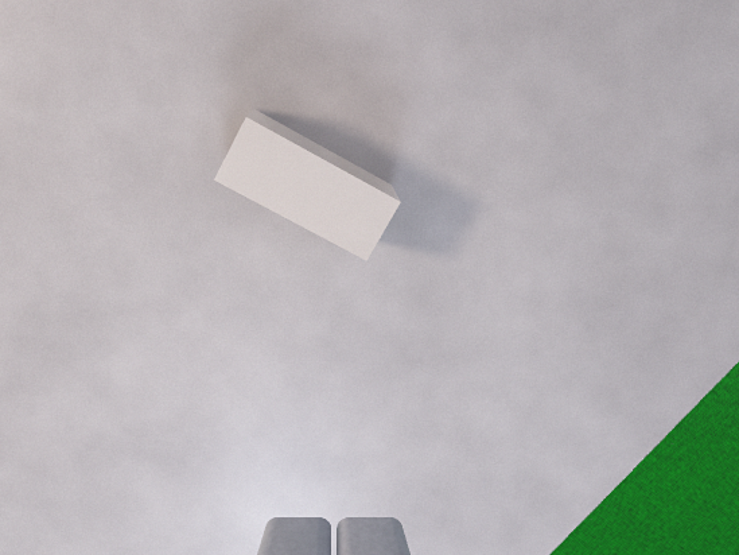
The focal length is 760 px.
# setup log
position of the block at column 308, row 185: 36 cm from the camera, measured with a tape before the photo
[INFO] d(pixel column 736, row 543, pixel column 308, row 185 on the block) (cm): 133
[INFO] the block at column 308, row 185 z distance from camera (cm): 36
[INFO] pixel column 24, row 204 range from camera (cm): 40.1
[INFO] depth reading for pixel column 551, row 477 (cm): 46.9
